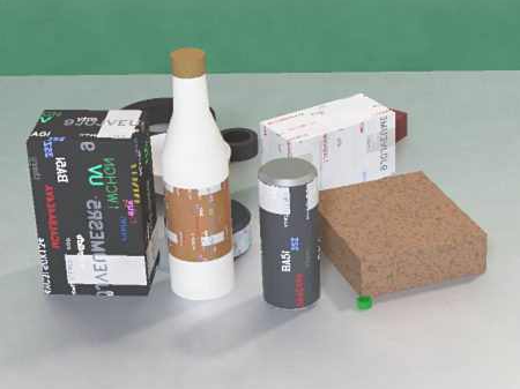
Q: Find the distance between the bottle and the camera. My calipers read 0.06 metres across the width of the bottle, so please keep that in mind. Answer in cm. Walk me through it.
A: True span: about 6.0 cm (as stated)
Endpoints: (163, 176), (228, 171)
Span in the image = sqrt((228 - 163)^2 + (176 - 171)^2) = 65 px
Focal length: about 1570 px
Depth = focal length * true span / span in the image = 1570 * 6.0 / 65 = 144.9 cm
